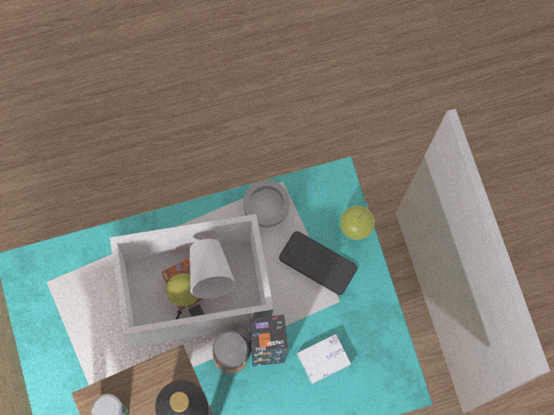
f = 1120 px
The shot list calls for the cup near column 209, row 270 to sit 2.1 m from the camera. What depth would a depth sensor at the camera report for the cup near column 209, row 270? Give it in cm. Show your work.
Physical size ≈ 12.1 cm
Edge pixels: (197, 241), (216, 297)
Size in the image = √((216 - 197)² + (297 - 241)²) = 59 px
Distance = focal length · physical size / size in the image = 1120 · 12.1 / 59 = 229.7 cm
